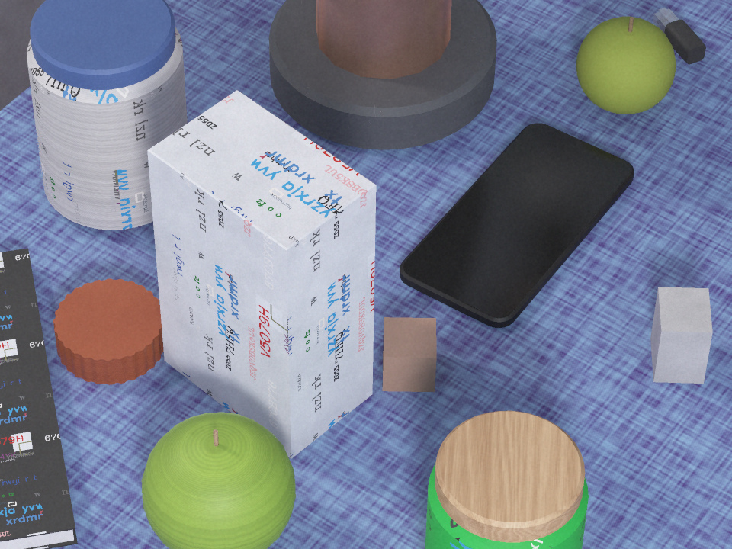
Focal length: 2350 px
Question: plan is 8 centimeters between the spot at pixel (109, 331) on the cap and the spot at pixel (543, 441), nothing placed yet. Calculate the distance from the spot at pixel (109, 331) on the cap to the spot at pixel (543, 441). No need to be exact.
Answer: 29 centimeters

